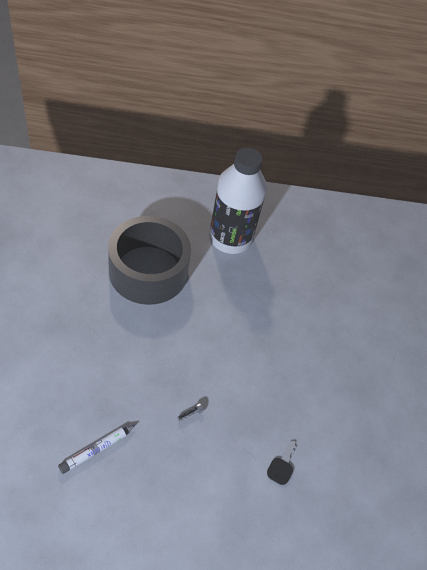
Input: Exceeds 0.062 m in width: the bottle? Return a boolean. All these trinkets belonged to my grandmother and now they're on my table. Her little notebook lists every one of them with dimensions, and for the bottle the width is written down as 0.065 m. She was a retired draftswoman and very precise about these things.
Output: true
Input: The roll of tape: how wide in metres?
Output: 0.108
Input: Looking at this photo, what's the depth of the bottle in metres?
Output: 0.836
